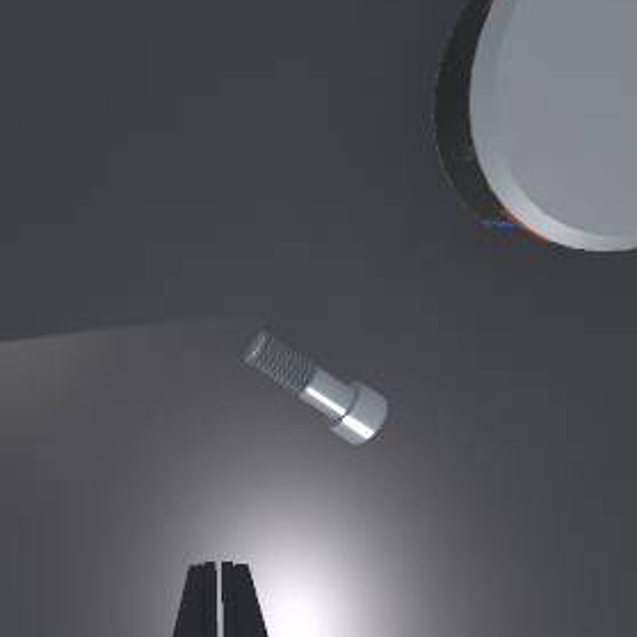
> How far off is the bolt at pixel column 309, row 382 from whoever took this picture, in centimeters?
20.1
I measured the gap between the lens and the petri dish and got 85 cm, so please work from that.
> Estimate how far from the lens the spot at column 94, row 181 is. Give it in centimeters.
19.1
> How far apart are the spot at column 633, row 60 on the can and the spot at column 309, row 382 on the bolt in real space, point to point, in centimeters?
11.3
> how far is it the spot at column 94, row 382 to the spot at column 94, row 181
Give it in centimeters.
6.5
